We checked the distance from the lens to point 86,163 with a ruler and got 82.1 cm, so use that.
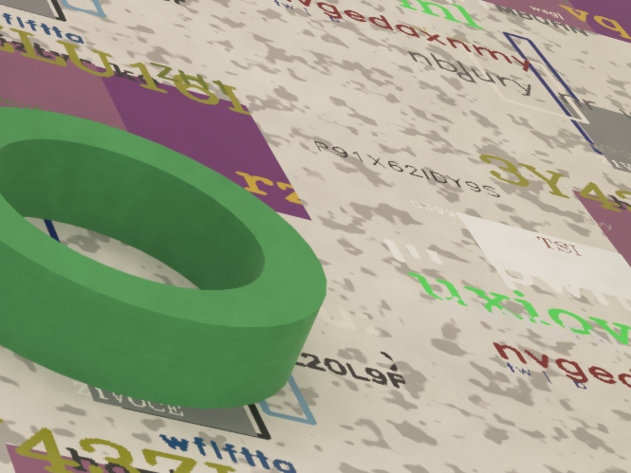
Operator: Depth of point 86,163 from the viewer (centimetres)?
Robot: 82.1cm
